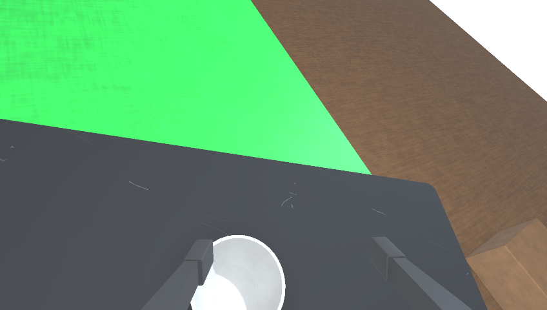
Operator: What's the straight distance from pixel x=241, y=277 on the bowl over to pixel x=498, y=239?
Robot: 71.8 inches.
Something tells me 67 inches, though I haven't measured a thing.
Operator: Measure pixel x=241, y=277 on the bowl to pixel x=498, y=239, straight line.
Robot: 71.8 inches.
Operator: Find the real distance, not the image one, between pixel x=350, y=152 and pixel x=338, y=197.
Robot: 3.6 inches.
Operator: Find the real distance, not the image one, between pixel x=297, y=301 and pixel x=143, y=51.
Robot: 15.5 inches.
